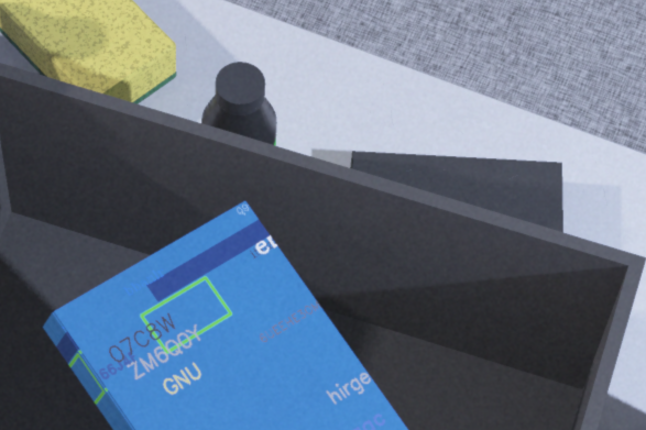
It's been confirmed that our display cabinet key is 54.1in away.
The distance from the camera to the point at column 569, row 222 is 56.6in.
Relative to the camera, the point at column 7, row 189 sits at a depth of 54.7in.
